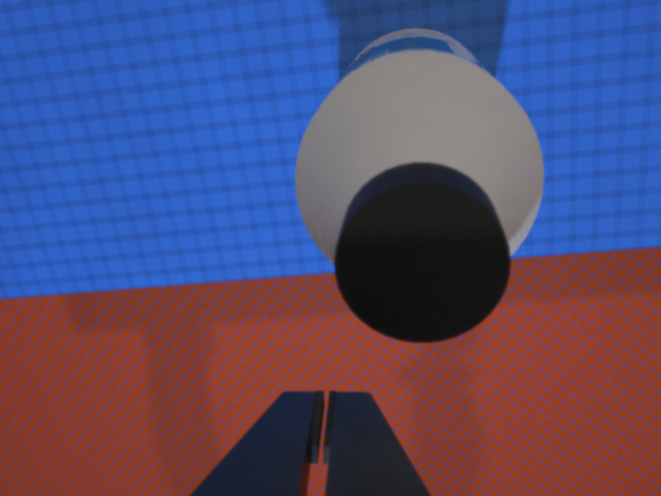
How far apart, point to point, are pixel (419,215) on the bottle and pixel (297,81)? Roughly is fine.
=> about 6 in
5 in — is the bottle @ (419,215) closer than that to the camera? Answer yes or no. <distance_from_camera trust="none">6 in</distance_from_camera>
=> yes
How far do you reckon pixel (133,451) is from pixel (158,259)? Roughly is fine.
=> about 43 in
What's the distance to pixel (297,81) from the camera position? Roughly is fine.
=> about 10 in
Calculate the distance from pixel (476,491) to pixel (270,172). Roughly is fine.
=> about 43 in
